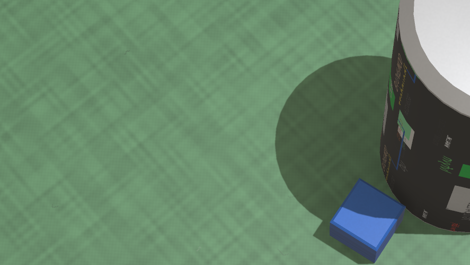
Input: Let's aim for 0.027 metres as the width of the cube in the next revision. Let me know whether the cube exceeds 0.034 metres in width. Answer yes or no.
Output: no
